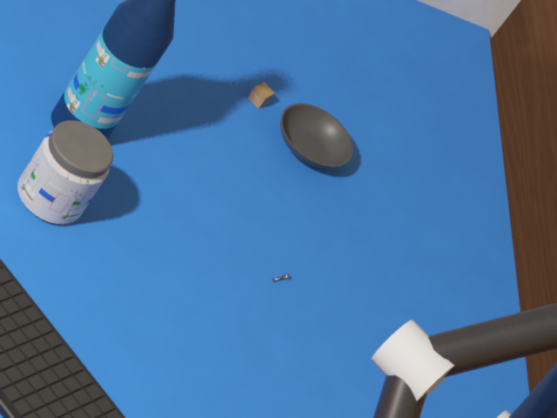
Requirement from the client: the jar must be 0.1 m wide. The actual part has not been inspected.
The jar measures 0.08 m across.
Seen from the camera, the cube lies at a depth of 2.97 m.
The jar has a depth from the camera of 2.6 m.
